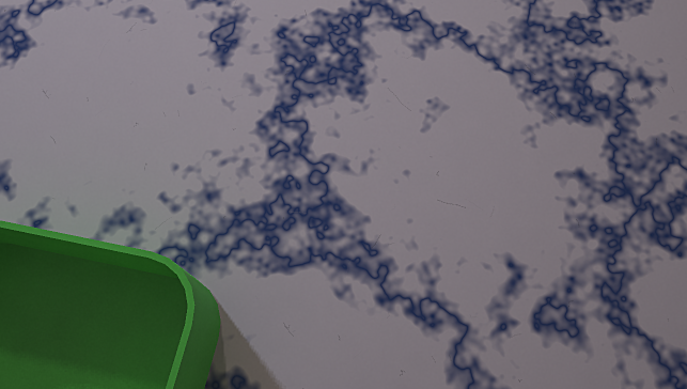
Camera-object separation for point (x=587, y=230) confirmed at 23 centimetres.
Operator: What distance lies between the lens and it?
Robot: 23 centimetres
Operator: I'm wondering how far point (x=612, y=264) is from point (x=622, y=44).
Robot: 10 centimetres
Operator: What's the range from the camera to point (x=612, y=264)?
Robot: 22.5 centimetres
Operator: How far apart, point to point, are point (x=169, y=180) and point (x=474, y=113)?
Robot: 13 centimetres
